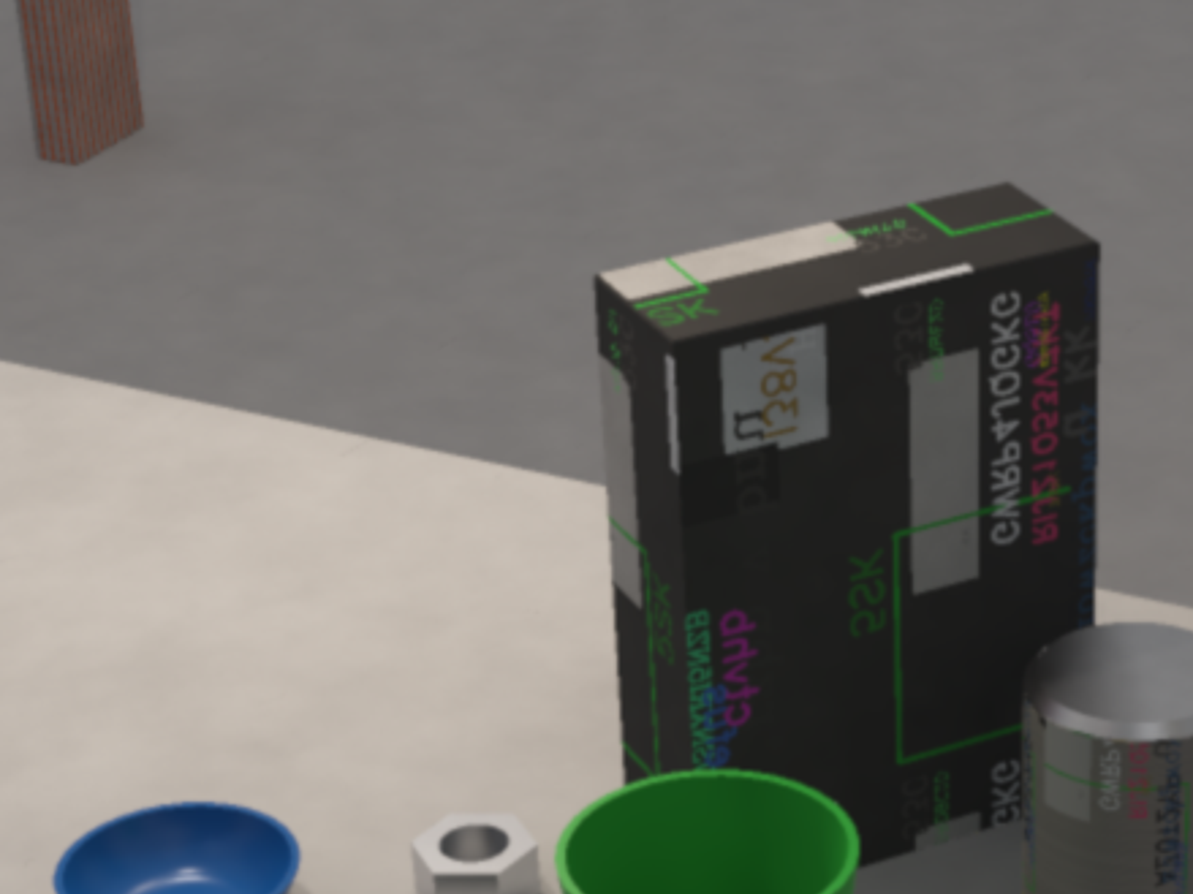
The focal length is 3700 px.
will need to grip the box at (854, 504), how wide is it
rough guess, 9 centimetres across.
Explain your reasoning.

Distance ≈ 126.9 cm
Edges: (609, 545), (1095, 515)
Size in pixels = √((1095 - 609)² + (545 - 515)²) = 487 px
Physical size = distance · size in pixels / focal length = 126.9 · 487 / 3700 = 16.7 cm
